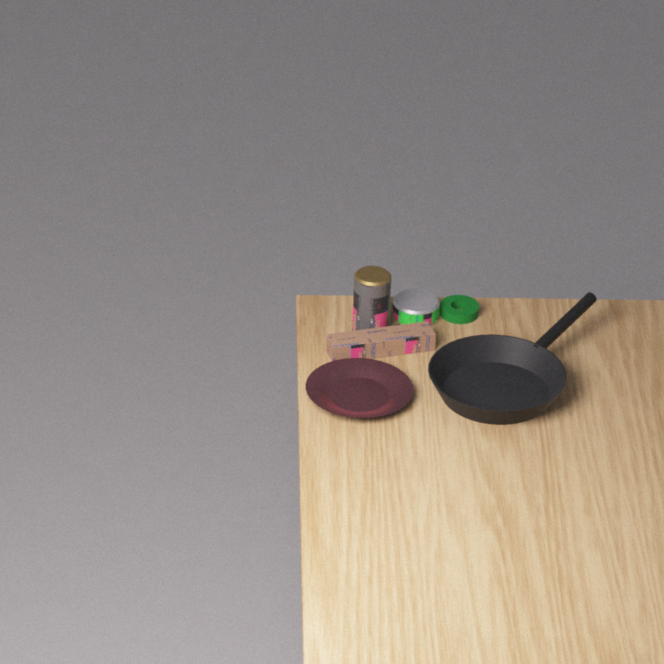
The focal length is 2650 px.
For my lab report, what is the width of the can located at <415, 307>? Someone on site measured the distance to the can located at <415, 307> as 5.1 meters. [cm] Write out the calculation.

Depth = 510.0 cm (your figure)
Edges: (392, 306), (439, 306)
Size in the image = 439 - 392 = 47 px
Actual size = depth * size in the image / focal length = 510.0 * 47 / 2650 = 9.0 cm
